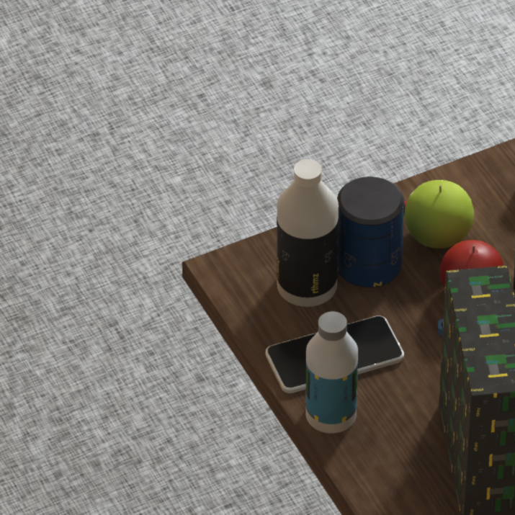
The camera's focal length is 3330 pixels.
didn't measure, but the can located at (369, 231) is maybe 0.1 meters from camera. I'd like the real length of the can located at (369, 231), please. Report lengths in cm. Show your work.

Distance ≈ 370.1 cm
Opposite edges: (370, 176), (370, 287)
Apparent size = 287 − 176 = 111 px
Real size = distance × apparent size ÷ focal length = 370.1 × 111 ÷ 3330 = 12.3 cm
